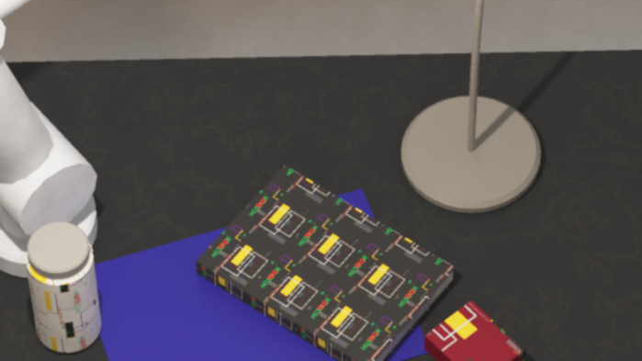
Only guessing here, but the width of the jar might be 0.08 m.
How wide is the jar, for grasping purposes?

0.07 m

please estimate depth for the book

3.68 m

